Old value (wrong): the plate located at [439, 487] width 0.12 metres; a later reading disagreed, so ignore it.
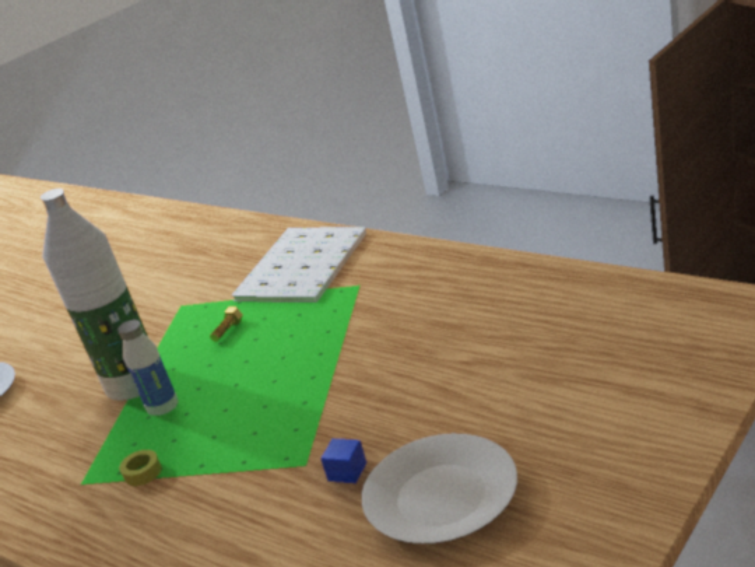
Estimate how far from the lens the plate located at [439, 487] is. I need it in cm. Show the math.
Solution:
True span ≈ 18.0 cm
Opposite edges: (363, 510), (513, 465)
Span in the image = √((513 − 363)² + (510 − 465)²) = 157 px
Focal length ≈ 1010 px
Depth = focal length × true span / span in the image = 1010 × 18.0 / 157 = 115.8 cm
